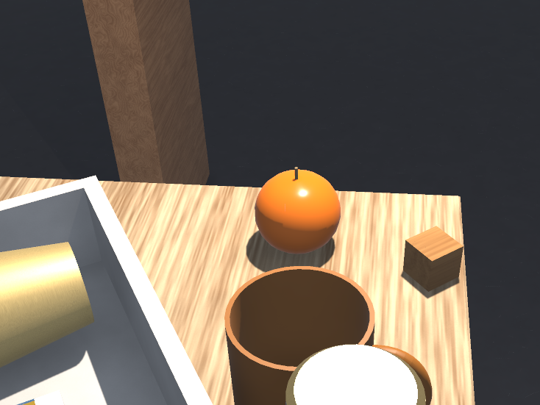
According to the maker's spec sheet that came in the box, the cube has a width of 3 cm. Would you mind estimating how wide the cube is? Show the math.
Actual size ≈ 3.0 cm, as given
Answer: 3.0 cm
